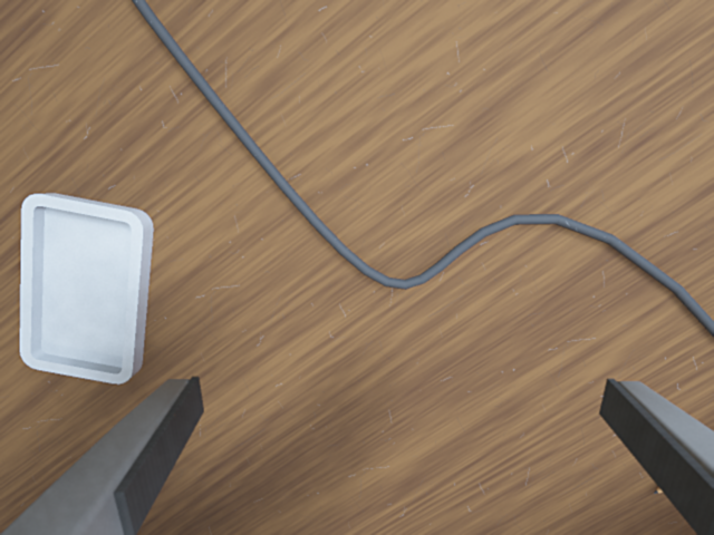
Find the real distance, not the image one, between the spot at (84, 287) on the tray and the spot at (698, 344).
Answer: 379mm.
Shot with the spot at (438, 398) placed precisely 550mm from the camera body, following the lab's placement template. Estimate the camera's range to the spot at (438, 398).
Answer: 550mm.
